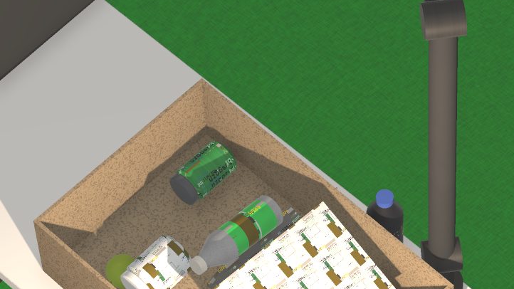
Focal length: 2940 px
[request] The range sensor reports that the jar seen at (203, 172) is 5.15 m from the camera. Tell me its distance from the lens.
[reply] 5.15 m
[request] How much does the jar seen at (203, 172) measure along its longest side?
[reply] 0.12 m
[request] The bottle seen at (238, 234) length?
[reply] 0.19 m
